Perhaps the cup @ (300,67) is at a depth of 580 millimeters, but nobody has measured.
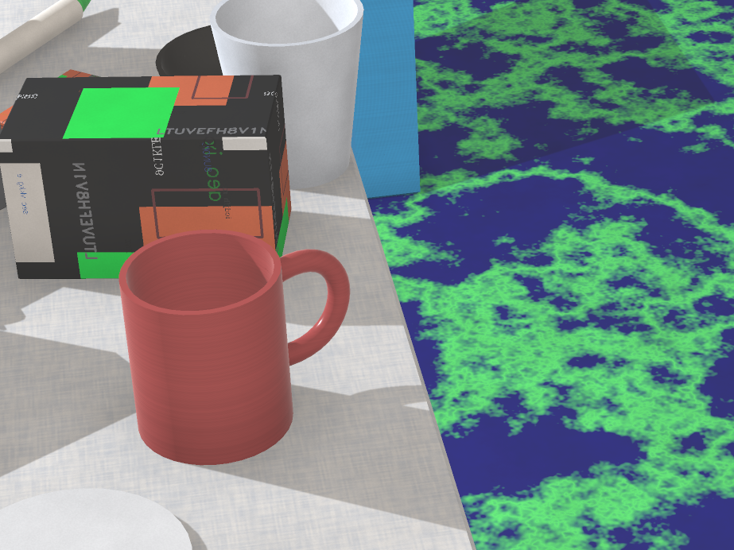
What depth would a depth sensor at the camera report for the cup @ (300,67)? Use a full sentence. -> The cup @ (300,67) is at a depth of 1003 millimeters.
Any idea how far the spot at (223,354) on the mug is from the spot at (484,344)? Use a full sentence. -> Taking depth into account, the spot at (223,354) on the mug and the spot at (484,344) are 1405 millimeters apart.
